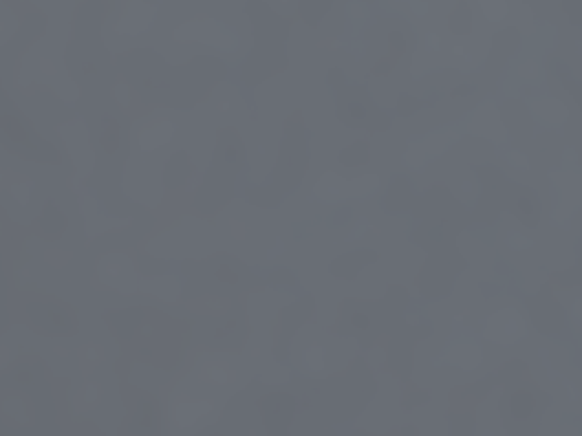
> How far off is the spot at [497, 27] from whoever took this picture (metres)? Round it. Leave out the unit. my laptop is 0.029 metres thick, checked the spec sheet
1.3
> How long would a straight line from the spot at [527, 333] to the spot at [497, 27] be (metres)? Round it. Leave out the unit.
0.1
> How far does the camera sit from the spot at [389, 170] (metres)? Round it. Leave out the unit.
1.3
